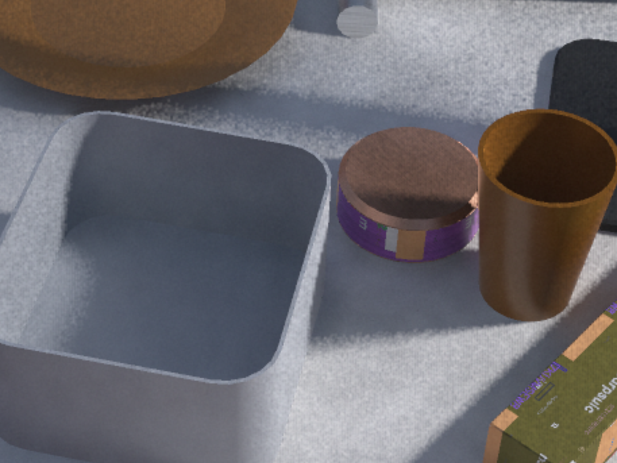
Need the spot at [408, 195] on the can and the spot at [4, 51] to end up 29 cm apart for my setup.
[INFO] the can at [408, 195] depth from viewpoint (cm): 94
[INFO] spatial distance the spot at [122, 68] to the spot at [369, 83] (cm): 16
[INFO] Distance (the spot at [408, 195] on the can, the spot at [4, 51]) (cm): 28
